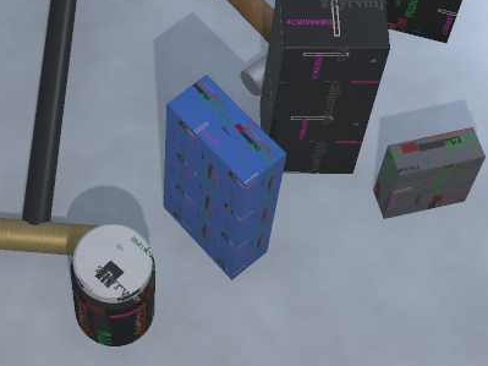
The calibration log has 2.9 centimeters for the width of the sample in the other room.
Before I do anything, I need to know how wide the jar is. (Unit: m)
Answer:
About 0.064 meters
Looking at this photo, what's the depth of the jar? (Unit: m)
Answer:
About 1.05 meters
